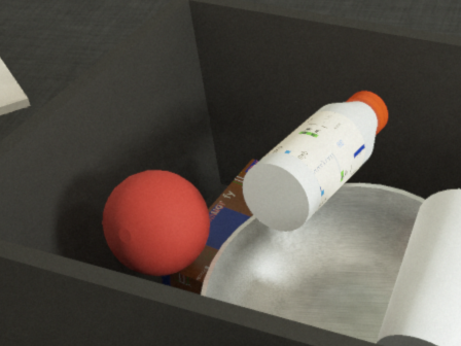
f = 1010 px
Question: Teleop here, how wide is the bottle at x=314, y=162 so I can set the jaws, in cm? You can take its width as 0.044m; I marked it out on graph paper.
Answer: 4.4 cm.

